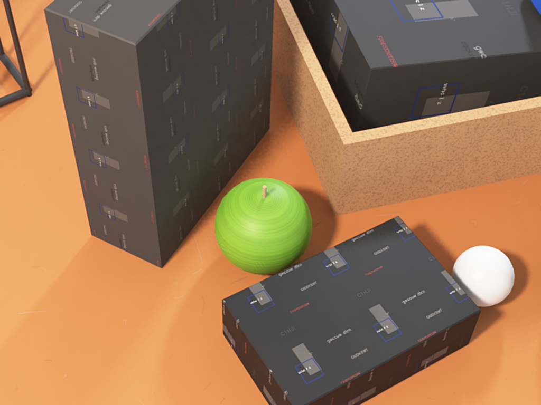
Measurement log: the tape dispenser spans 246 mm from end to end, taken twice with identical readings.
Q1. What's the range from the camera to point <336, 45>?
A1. Approximately 682 mm.

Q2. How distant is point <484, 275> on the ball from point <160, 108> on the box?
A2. Approximately 230 mm.

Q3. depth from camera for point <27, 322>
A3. Approximately 581 mm.

